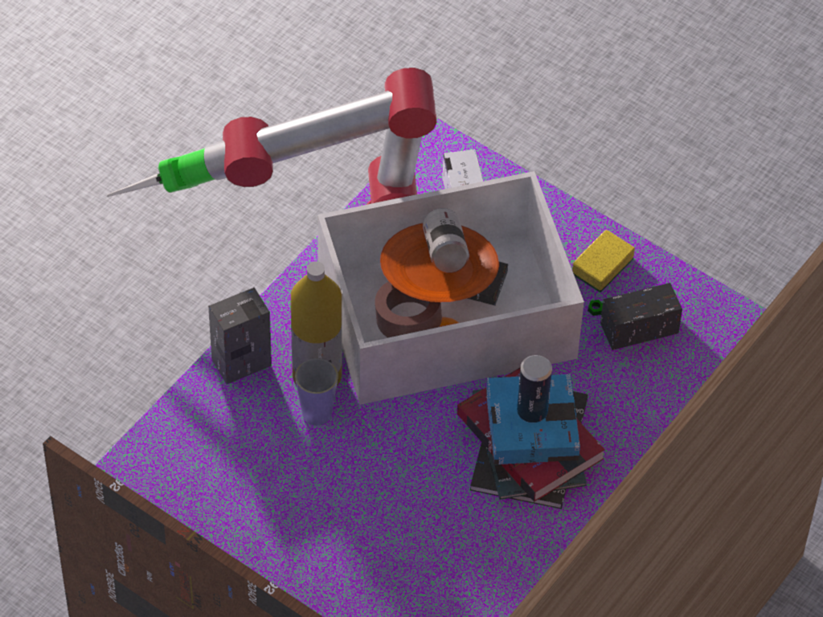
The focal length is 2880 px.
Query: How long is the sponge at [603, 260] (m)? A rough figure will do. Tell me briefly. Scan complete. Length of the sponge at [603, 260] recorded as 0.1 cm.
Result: Roughly 0.1 metres. The 0.1 cm figure must have the wrong number or unit.
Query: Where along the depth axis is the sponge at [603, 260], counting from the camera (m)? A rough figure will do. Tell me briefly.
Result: Its depth is about 5.2 metres.
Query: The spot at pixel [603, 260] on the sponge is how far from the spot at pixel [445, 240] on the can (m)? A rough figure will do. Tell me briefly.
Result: approx 0.4 metres
